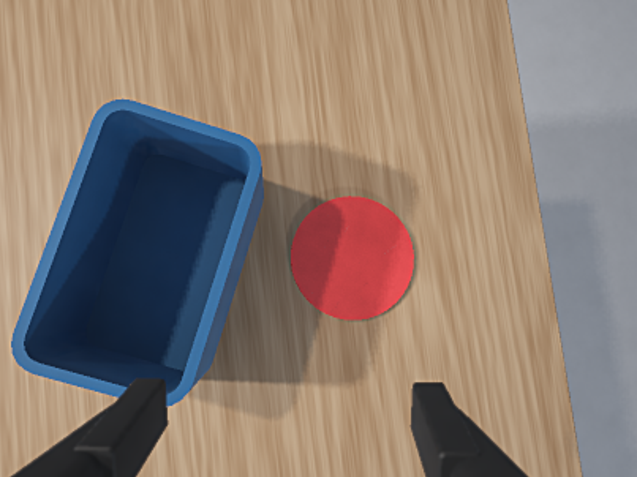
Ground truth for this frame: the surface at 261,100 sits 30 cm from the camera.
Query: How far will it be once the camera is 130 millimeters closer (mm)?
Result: 170 millimeters
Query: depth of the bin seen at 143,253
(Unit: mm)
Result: 279 millimeters
